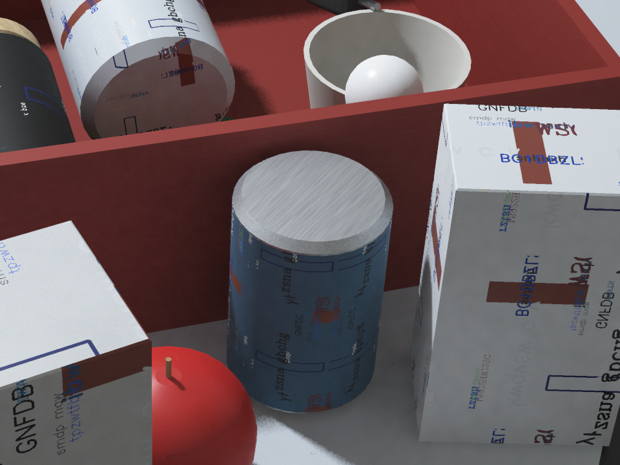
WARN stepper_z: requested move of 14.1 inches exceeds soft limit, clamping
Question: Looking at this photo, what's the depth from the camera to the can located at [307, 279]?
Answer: 29.4 inches.

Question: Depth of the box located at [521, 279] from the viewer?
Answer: 28.8 inches.

